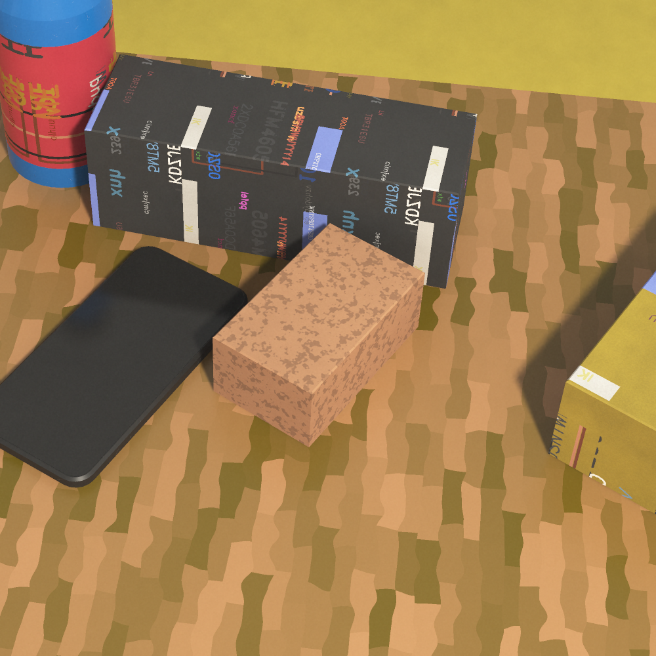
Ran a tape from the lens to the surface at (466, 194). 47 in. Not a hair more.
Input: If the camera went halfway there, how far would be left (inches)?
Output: 23.5
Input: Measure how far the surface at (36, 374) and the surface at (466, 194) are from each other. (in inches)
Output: 14
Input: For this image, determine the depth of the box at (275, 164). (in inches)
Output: 42.2
